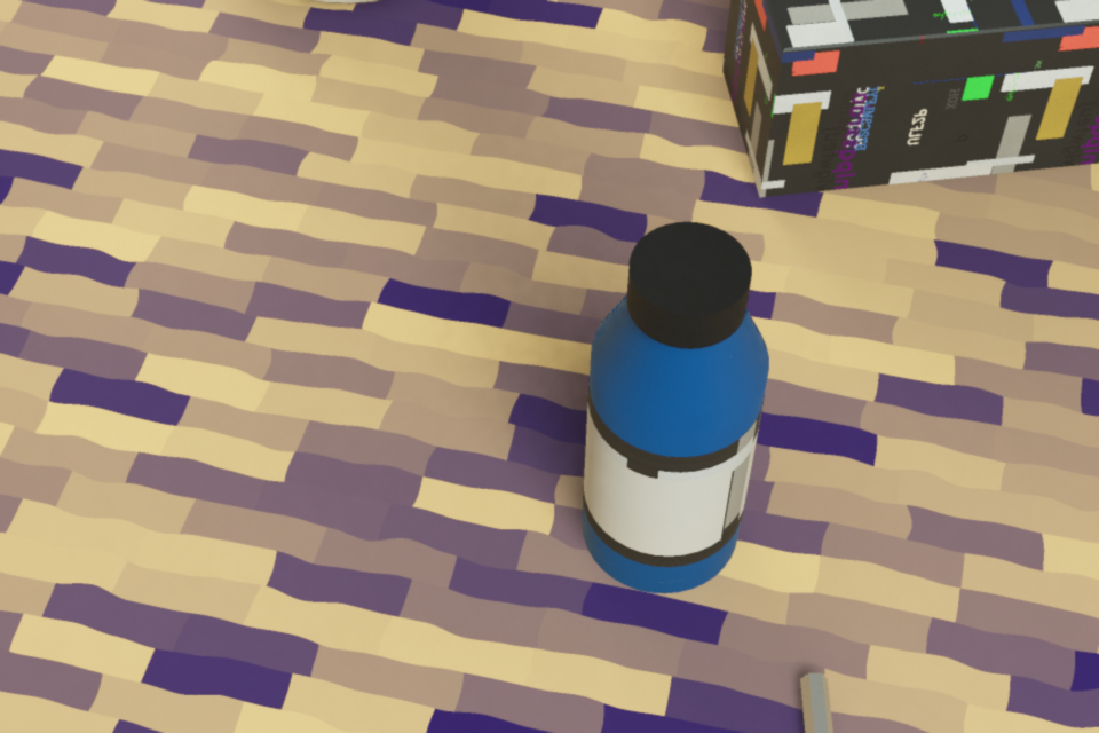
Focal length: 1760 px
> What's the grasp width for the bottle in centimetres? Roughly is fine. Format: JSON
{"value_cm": 4}
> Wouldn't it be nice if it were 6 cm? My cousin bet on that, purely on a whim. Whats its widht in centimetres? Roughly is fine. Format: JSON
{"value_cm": 4}
